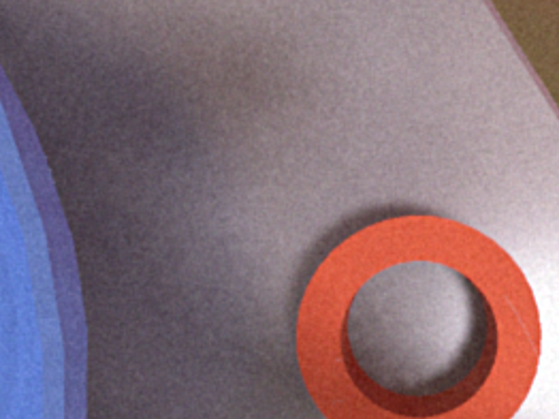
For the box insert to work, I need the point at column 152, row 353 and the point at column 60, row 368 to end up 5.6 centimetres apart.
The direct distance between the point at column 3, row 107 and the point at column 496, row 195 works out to 9.8 centimetres.
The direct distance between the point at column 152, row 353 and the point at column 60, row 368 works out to 6.6 centimetres.
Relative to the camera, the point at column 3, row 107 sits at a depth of 10.3 centimetres.
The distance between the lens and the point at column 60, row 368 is 10.1 centimetres.
